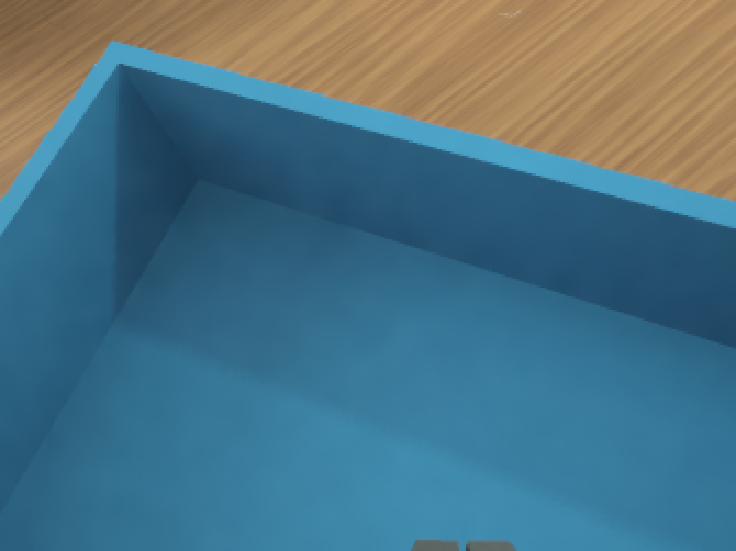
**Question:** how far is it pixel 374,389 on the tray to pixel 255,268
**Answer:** 3.3 centimeters

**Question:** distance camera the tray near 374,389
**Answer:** 12.7 centimeters

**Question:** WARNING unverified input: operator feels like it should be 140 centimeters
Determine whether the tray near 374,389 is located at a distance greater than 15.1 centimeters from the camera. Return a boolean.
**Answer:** false

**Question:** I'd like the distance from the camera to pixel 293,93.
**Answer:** 11.2 centimeters

